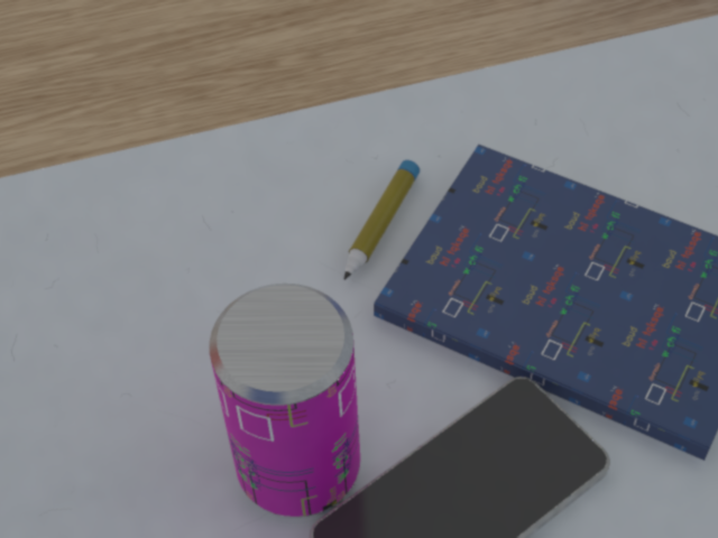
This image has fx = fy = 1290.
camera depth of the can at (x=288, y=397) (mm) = 569
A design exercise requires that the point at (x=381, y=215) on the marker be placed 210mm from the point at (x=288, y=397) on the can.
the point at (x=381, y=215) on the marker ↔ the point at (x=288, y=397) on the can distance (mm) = 221
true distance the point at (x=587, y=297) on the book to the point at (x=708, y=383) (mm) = 83
